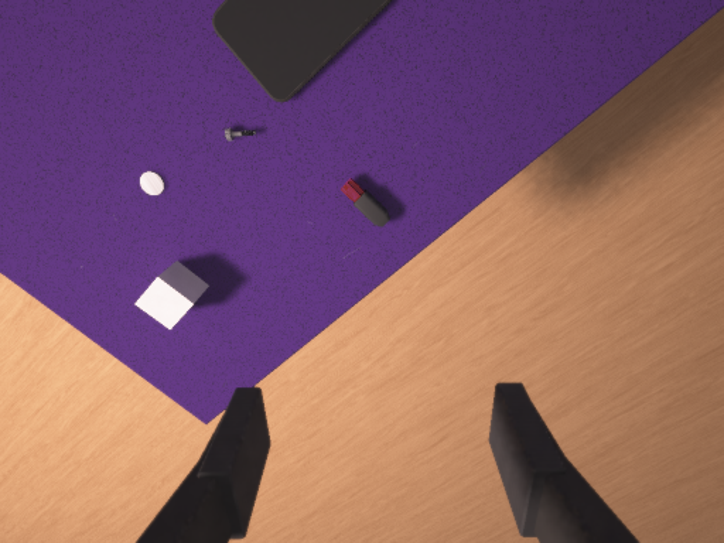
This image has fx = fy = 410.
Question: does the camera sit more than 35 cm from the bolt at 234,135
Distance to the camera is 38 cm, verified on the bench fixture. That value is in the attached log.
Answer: Yes.

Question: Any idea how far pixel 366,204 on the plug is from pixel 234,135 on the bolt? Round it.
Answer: 14 cm.

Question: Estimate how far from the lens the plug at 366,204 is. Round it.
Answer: 39 cm.

